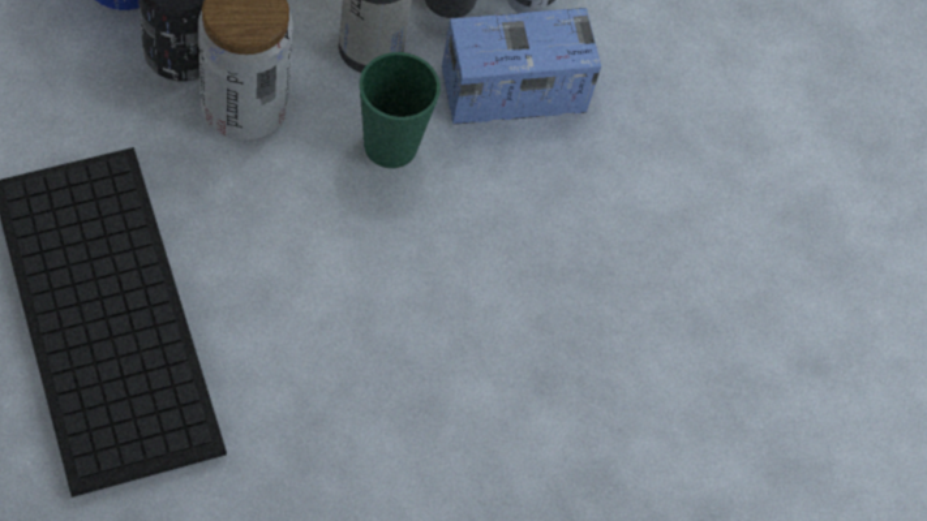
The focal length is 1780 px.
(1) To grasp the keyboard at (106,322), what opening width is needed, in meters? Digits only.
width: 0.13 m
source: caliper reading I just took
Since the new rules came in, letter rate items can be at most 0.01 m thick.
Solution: 0.13
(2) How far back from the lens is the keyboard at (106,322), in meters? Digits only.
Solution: 1.51
